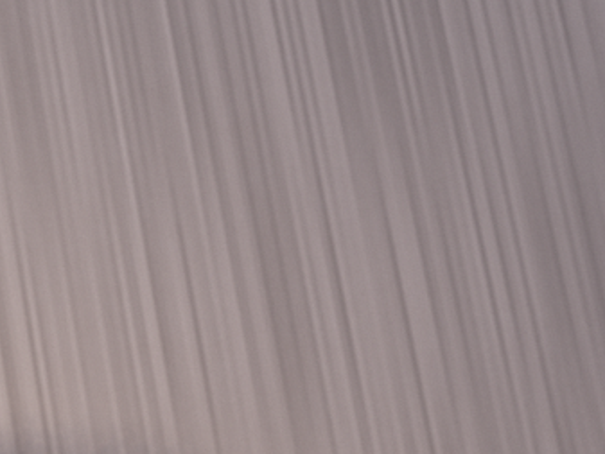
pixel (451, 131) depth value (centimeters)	40.8
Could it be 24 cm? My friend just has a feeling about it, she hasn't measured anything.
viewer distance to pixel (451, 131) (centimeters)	40.8
